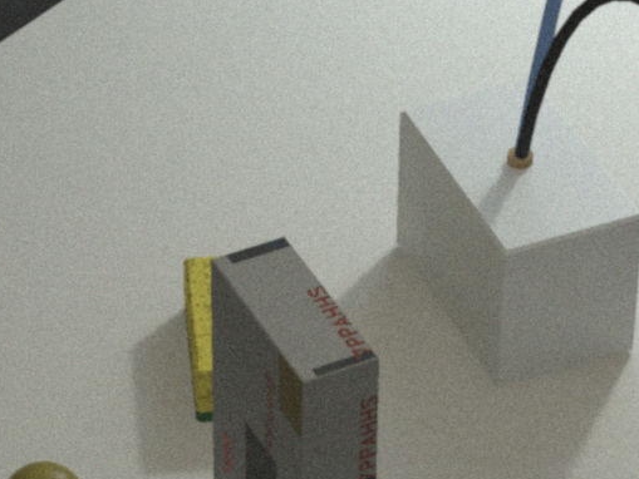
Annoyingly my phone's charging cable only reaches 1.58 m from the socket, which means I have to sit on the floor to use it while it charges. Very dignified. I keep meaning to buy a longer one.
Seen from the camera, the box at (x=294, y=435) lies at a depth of 1.69 m.
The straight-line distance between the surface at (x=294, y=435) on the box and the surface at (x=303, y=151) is 0.39 m.
